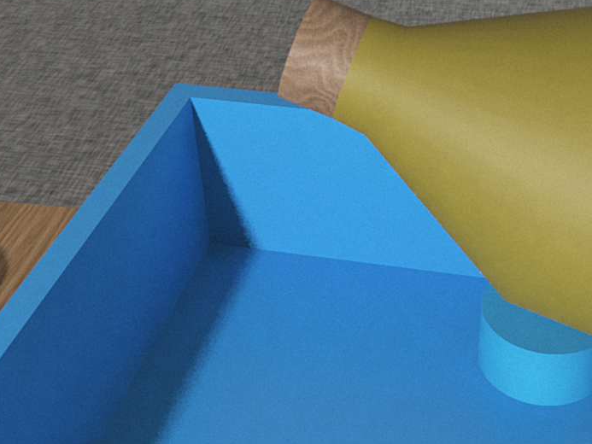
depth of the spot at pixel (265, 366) Approx. 375 mm.
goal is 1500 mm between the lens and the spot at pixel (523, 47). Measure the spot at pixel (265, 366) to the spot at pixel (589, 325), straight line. Approx. 150 mm.
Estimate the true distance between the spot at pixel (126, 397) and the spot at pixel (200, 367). Approx. 28 mm.
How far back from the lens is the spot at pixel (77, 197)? Approx. 2122 mm.
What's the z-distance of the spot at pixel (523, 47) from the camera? Approx. 245 mm.
